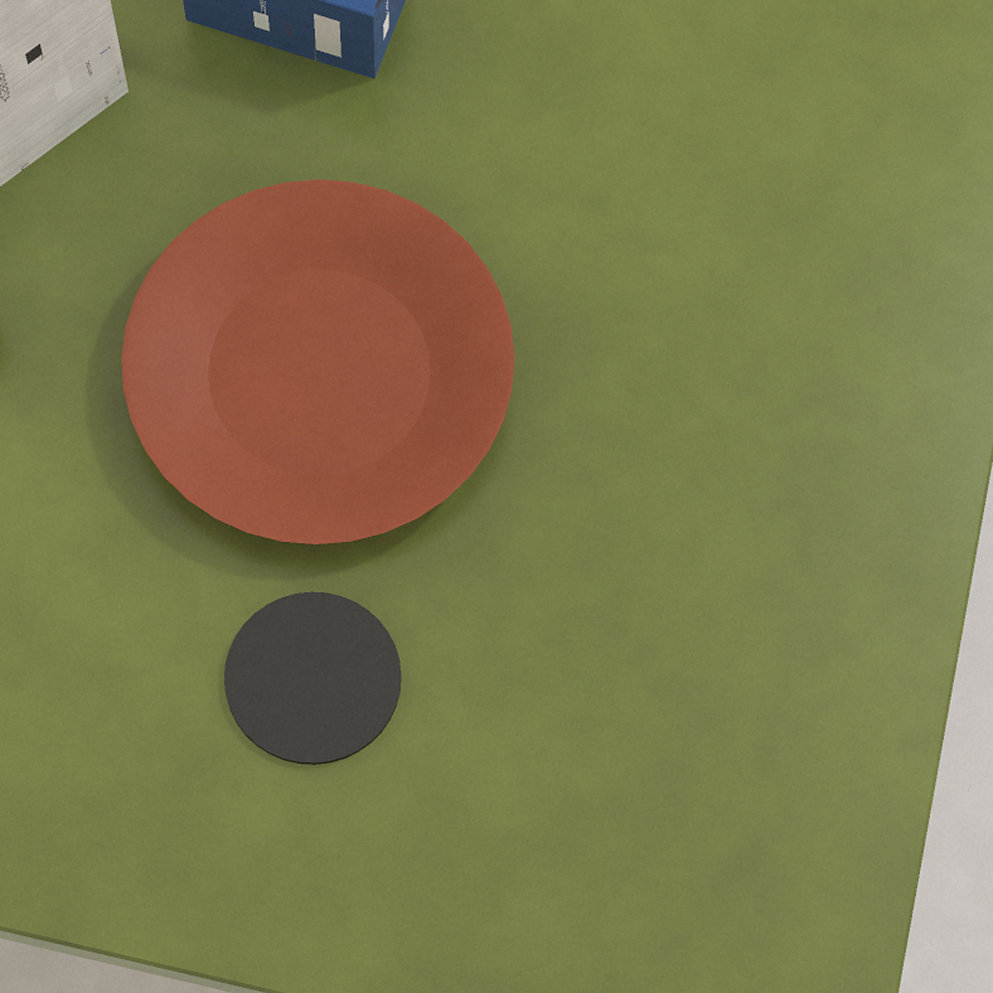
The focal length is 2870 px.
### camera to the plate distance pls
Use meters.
1.58

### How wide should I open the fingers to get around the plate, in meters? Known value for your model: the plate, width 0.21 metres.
0.21

